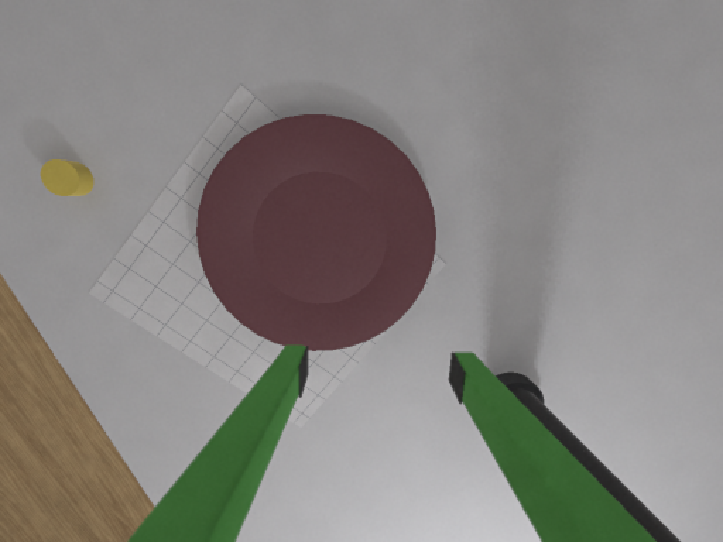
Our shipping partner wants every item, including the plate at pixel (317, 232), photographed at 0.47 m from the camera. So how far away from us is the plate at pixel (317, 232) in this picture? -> 0.383 m
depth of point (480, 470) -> 0.492 m
